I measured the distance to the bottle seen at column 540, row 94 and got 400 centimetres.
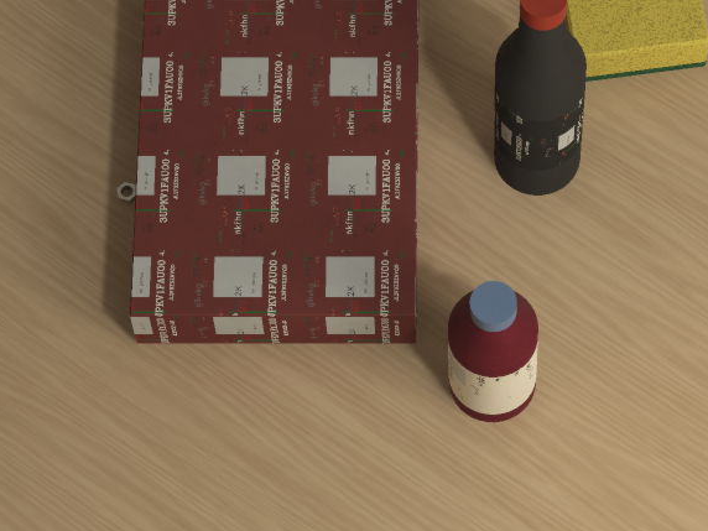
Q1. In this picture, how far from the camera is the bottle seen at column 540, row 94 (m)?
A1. 4 m.

